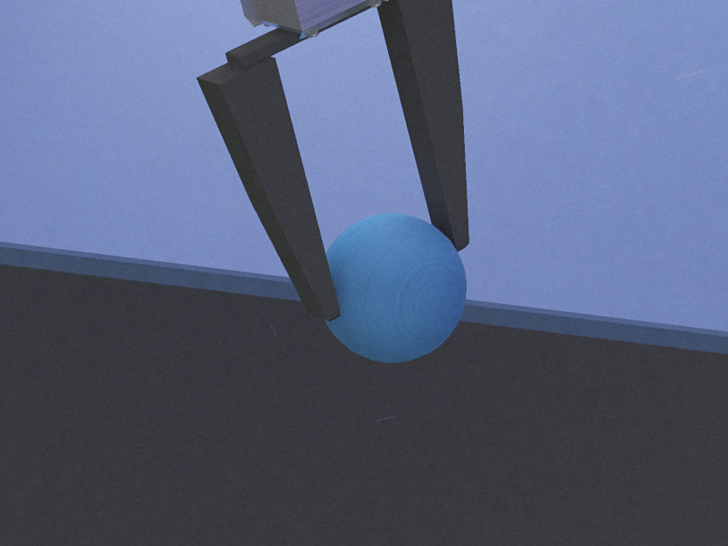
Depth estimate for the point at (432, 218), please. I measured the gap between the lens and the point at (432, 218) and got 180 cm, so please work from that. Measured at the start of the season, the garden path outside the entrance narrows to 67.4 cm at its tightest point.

180 cm.

